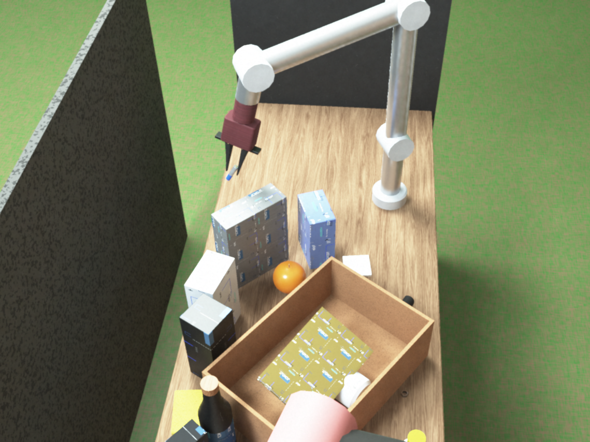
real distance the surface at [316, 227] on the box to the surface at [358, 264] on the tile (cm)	16
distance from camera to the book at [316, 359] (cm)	142
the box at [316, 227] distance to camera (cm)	161
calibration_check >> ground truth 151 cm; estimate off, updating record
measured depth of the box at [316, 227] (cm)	151
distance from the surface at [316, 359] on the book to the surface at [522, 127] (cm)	183
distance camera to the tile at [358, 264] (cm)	160
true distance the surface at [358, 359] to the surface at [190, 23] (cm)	245
